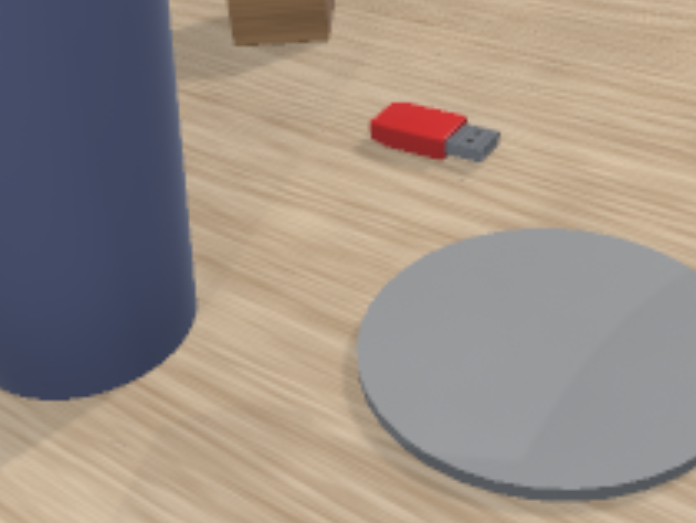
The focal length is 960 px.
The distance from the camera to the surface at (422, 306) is 9 in.
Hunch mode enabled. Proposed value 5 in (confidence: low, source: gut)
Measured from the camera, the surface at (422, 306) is 9 in away.
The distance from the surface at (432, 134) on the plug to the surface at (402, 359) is 4 in.
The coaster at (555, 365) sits 9 in from the camera.
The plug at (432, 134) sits 12 in from the camera.
